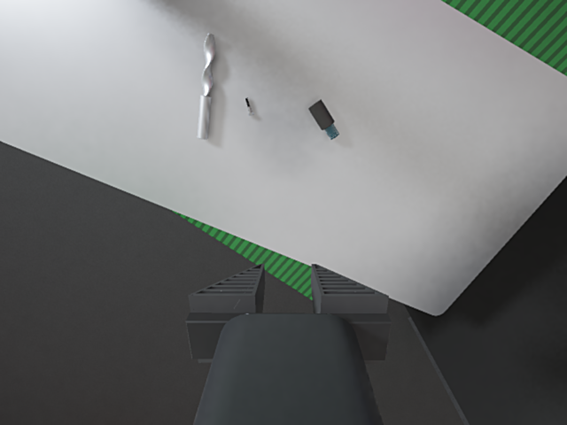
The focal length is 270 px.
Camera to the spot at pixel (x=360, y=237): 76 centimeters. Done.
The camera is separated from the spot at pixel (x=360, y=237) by 76 centimeters.
